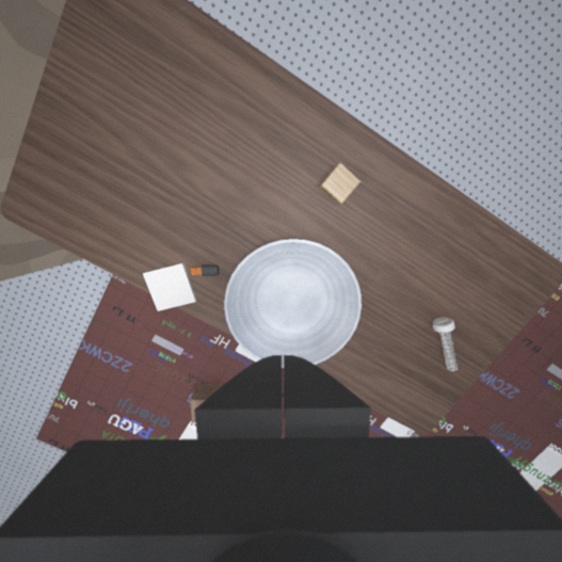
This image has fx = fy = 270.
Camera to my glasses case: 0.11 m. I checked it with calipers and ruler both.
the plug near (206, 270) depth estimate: 0.31 m.
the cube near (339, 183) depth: 0.27 m.
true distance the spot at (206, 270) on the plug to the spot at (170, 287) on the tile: 0.05 m.
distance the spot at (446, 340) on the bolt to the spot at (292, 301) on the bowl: 0.19 m.
